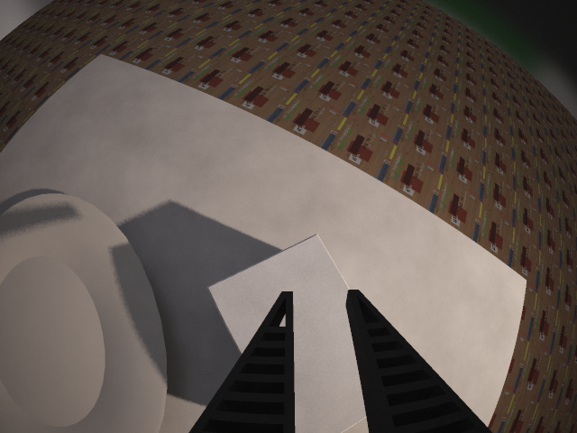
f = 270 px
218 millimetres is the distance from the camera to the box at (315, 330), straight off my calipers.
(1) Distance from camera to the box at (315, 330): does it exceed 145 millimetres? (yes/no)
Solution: Yes
